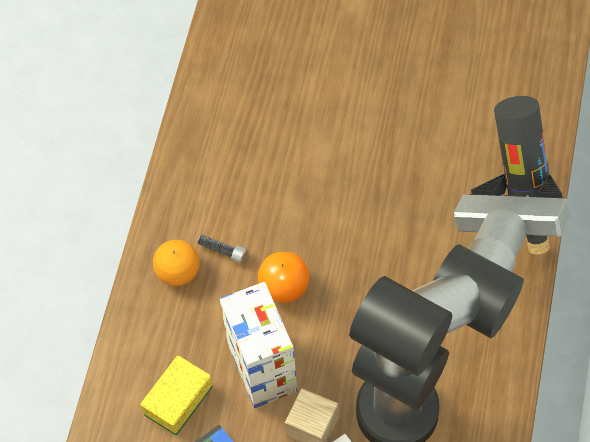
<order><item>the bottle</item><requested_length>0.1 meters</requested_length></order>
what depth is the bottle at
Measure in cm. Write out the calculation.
Actual size ≈ 13.7 cm
Edge pixels: (514, 96), (530, 195)
Size in pixels = sqrt((530 - 514)^2 + (195 - 96)^2) = 100 px
Focal length ≈ 1550 px
Depth = focal length * actual size / size in pixels = 1550 * 13.7 / 100 = 212.3 cm
